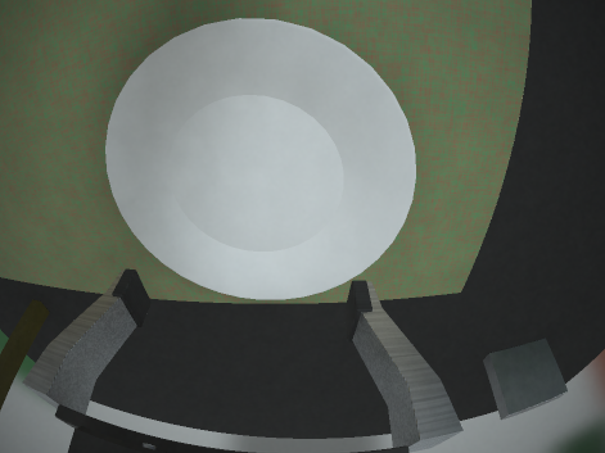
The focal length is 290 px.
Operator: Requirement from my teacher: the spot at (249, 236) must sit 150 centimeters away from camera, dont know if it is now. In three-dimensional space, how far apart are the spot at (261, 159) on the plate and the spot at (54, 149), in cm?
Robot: 21.1
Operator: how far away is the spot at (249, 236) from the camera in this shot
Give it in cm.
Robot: 25.8
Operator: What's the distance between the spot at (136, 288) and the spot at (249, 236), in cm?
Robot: 14
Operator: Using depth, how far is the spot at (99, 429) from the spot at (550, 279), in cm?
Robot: 206.8
